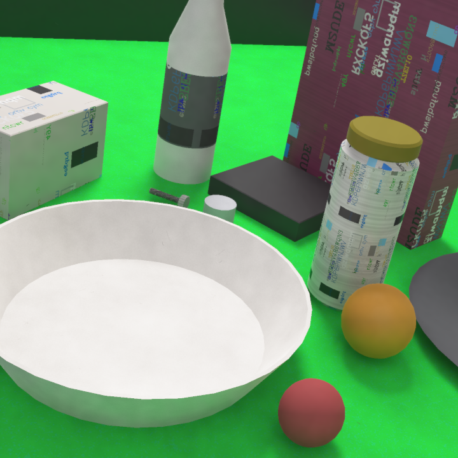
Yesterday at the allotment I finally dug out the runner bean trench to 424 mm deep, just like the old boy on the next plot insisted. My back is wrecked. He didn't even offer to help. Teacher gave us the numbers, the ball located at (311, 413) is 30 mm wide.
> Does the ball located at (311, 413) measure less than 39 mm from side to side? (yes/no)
Yes
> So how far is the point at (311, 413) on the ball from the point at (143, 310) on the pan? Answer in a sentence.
A string stretched from the point at (311, 413) on the ball to the point at (143, 310) on the pan would measure 125 mm.
